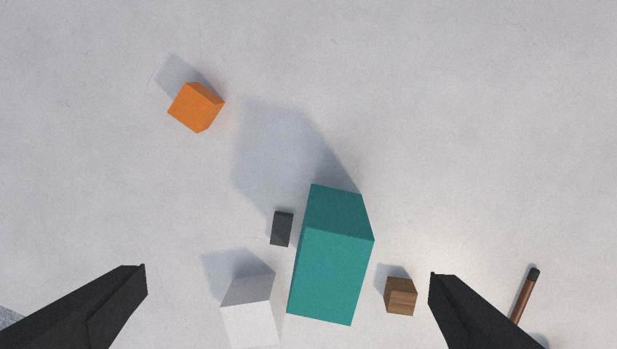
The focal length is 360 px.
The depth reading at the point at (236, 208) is 35 centimetres.
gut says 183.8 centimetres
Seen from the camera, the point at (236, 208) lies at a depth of 35 centimetres.
